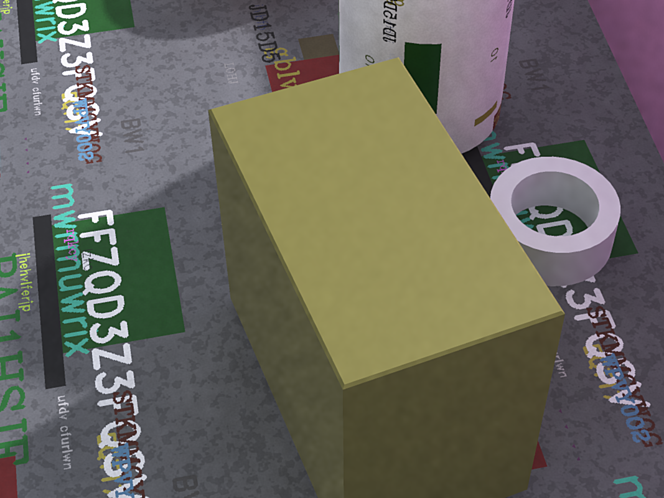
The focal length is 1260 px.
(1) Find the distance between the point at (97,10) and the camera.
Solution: 56.1 centimeters
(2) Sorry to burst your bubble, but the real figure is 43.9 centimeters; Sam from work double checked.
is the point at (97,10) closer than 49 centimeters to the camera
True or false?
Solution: true
